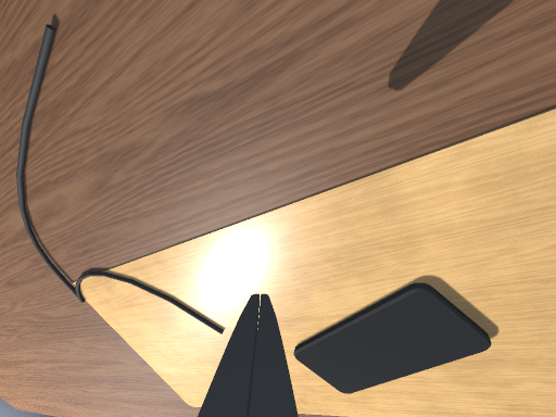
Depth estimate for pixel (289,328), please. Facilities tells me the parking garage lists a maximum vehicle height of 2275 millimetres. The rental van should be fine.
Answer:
Relative to the camera, pixel (289,328) sits at a depth of 245 millimetres.
